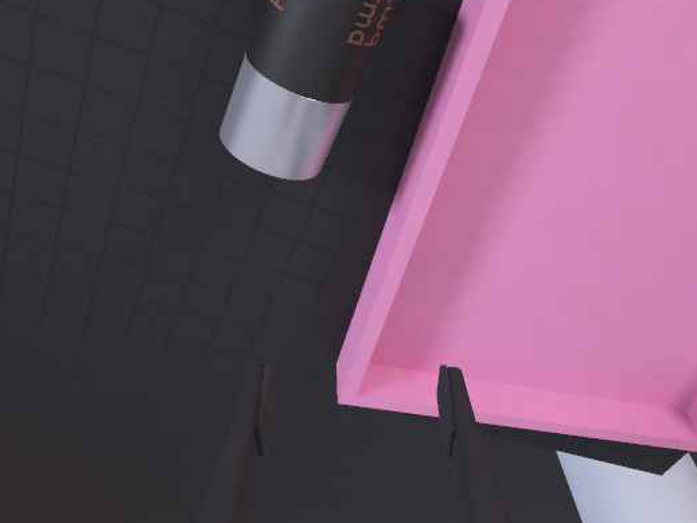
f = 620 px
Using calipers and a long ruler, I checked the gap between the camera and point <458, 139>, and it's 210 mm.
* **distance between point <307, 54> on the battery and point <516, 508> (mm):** 1801
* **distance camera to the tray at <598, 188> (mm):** 224
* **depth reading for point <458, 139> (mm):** 210
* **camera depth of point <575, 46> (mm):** 192
